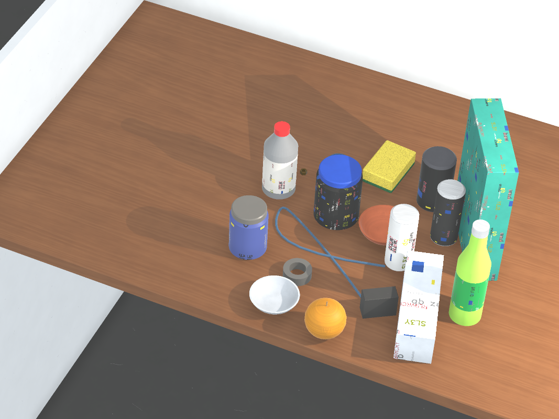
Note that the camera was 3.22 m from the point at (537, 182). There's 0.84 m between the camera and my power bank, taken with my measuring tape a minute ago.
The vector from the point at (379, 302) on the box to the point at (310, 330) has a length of 0.14 m.
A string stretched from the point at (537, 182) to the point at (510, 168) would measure 0.4 m.
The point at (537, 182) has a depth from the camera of 3.22 m.
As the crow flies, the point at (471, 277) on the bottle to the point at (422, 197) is 0.32 m.
